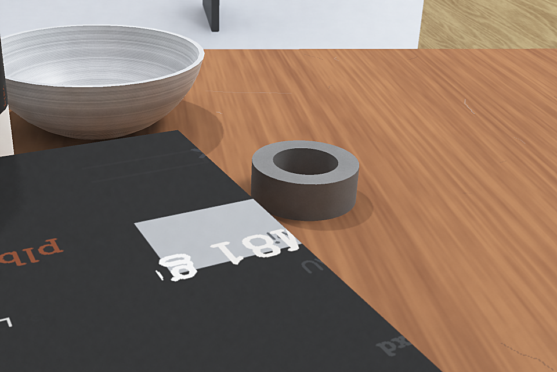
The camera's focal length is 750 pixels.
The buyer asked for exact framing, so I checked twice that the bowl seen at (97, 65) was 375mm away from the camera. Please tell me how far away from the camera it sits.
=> 375mm.
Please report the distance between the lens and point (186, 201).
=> Approx. 226mm.
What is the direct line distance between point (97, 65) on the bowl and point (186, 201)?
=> Approx. 174mm.
